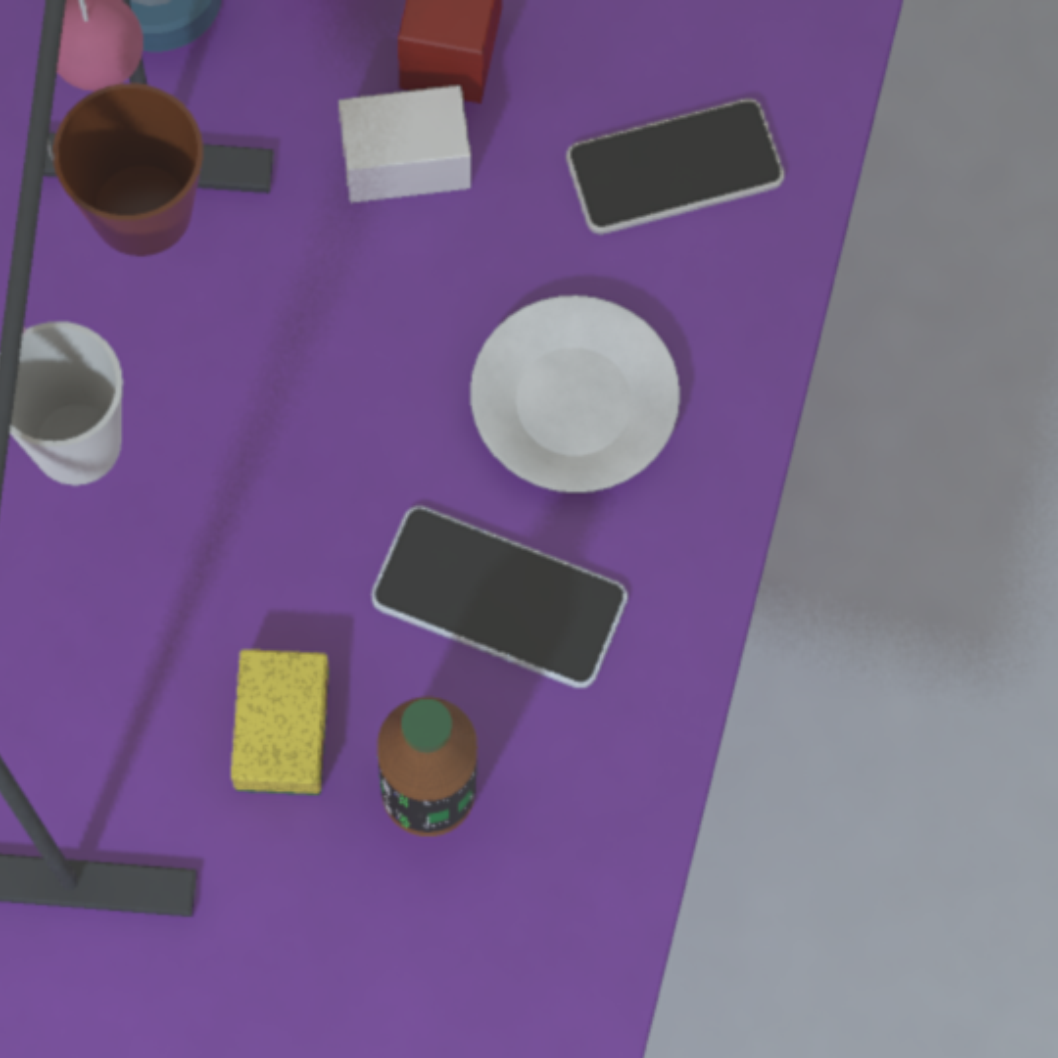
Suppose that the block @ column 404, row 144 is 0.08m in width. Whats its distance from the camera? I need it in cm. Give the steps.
Actual span = 8.0 cm (your figure)
Edges: (343, 151), (468, 136)
Span in pixels = √((468 − 343)² + (151 − 136)²) = 126 px
Focal length ≈ 2910 px
Depth = focal length × actual span / span in pixels = 2910 × 8.0 / 126 = 184.8 cm
